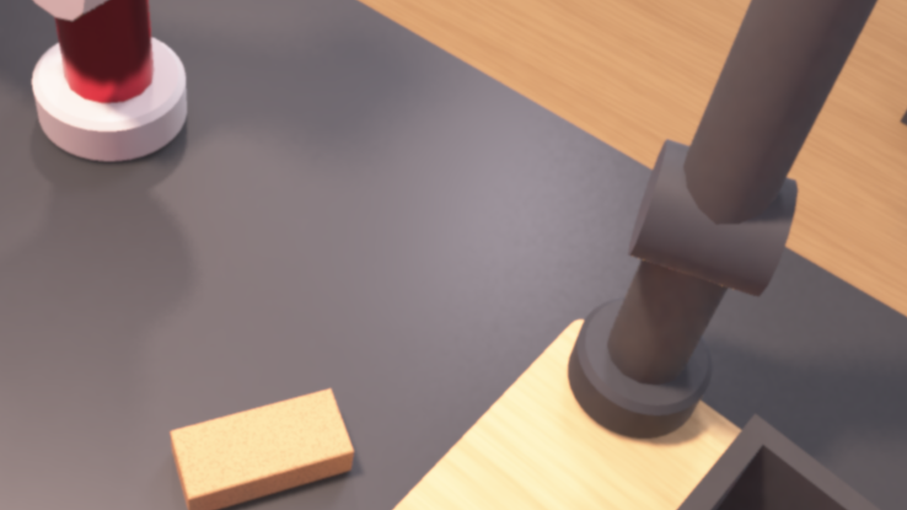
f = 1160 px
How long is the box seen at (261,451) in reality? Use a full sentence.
Along its longest axis, the box seen at (261,451) measures 0.086 meters.
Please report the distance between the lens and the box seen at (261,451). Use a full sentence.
The scene depth at the box seen at (261,451) is 0.594 meters.
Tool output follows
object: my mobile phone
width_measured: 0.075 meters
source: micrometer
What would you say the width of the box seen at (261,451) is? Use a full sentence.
Edge to edge, the box seen at (261,451) spans 0.044 meters.
